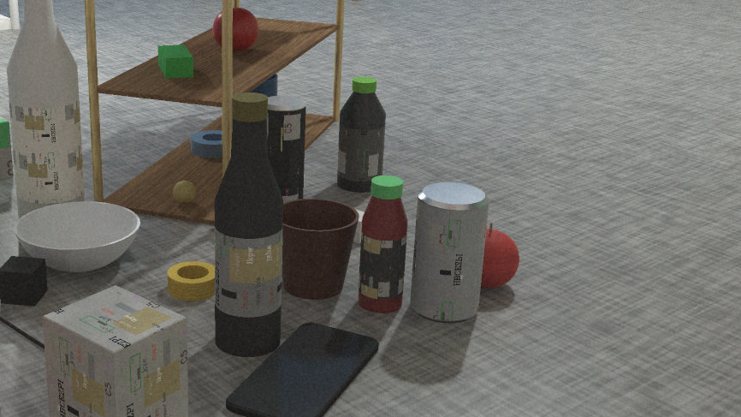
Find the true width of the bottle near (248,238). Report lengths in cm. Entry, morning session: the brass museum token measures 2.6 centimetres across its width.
5.8
